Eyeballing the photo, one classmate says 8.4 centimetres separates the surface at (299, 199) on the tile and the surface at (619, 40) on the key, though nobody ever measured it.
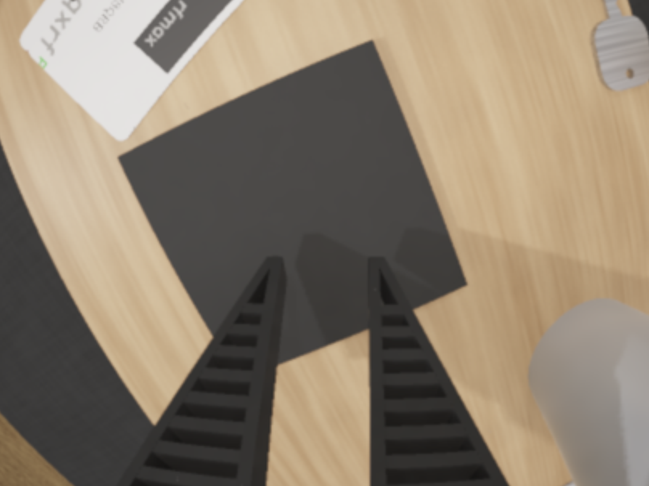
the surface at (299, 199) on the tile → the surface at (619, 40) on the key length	12.3 centimetres
